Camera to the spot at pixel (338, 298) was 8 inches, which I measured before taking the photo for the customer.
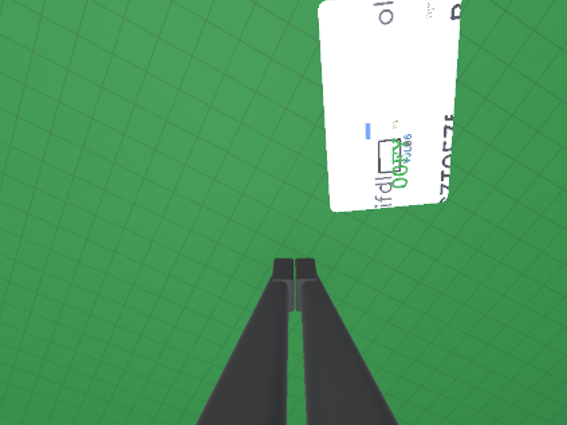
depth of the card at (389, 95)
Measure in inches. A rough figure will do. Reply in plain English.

Depth: 6 inches.

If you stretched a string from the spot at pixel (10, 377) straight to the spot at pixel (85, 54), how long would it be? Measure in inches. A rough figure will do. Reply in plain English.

I get 9 inches.

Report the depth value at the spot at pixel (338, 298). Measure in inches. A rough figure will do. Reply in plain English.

It's 8 inches away.

